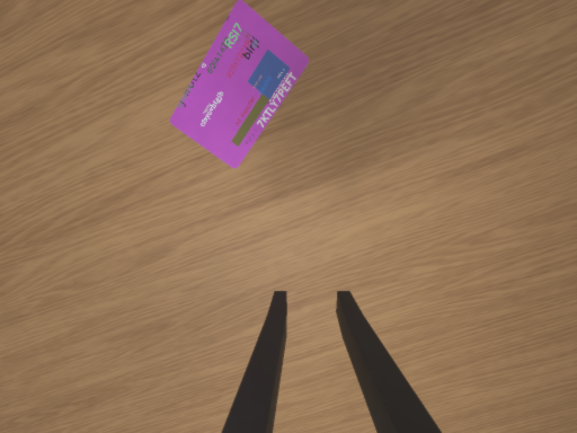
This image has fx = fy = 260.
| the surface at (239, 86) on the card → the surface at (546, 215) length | 10 inches. |
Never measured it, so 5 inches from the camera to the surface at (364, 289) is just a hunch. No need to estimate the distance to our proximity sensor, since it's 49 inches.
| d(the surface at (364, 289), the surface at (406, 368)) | 4 inches. |
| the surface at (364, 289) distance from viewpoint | 8 inches. |
